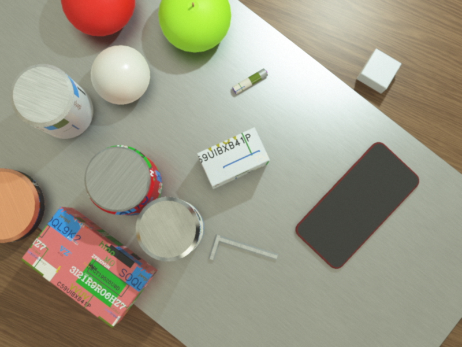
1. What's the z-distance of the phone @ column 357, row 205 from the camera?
90.1 centimeters
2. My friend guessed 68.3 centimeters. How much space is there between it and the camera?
90.1 centimeters
